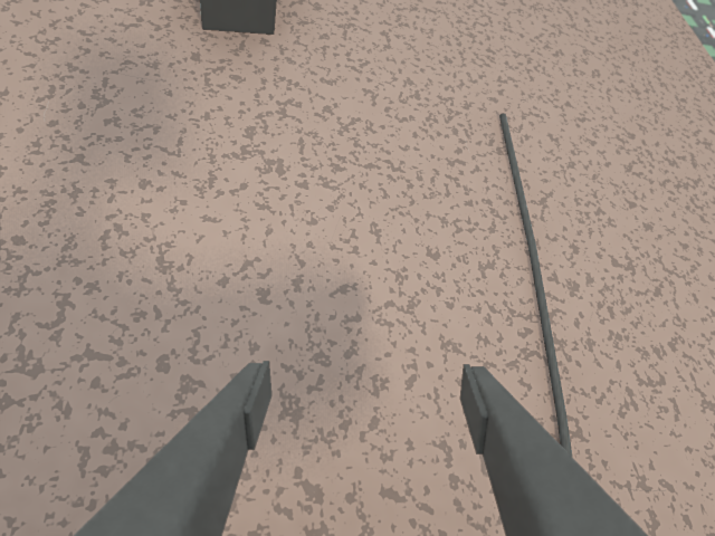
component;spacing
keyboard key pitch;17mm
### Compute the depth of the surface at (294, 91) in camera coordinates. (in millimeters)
219mm

